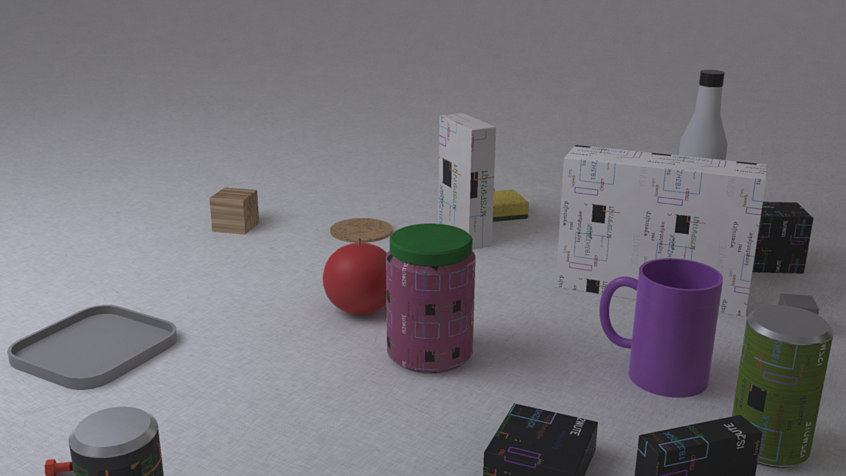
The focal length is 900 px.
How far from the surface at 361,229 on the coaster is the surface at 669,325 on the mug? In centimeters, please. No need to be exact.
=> 54 cm
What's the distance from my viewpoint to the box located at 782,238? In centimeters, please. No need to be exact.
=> 111 cm
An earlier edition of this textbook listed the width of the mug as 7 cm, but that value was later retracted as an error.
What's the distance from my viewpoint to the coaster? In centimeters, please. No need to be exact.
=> 125 cm
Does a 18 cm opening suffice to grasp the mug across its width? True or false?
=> True
